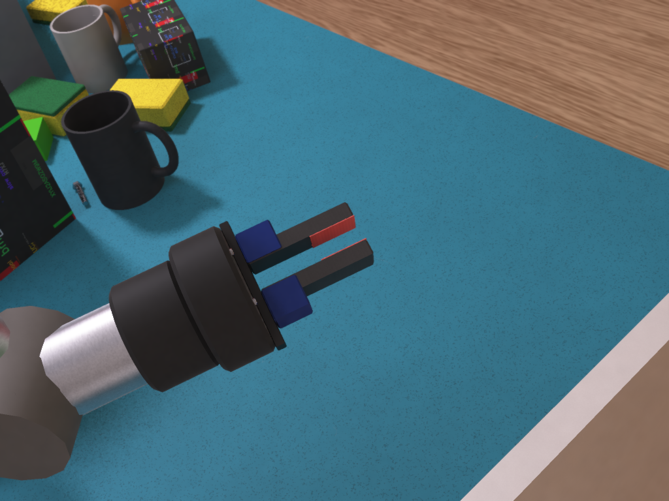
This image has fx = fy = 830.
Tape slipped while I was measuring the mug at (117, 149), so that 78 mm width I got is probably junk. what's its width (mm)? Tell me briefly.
Around 89 mm across.
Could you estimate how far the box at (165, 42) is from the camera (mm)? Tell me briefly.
963 mm.
